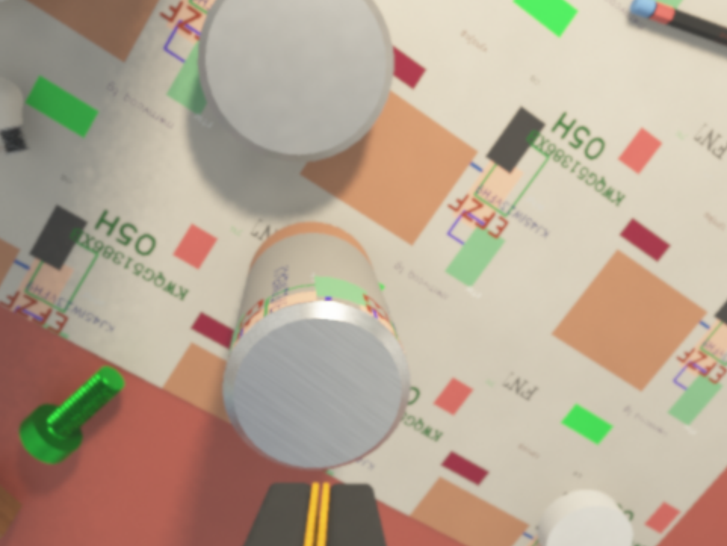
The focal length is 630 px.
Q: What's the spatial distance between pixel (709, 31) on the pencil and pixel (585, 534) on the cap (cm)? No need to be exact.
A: 29 cm or so.
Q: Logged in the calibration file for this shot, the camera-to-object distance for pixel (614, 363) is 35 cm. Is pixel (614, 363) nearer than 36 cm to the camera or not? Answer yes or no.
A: yes
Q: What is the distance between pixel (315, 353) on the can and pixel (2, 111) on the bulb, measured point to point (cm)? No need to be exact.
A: It comes to 18 cm.
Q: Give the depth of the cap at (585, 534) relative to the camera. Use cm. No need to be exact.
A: That's 37 cm.
